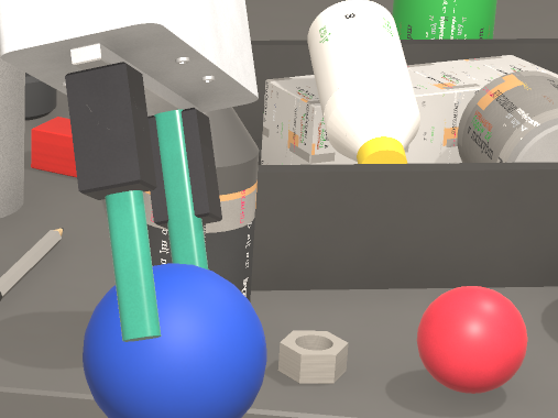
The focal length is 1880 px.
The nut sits 1 m from the camera.
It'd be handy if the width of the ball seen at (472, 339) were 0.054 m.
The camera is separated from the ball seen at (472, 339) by 0.964 m.
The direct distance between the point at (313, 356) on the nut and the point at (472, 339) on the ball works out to 0.085 m.
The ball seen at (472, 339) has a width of 0.055 m.
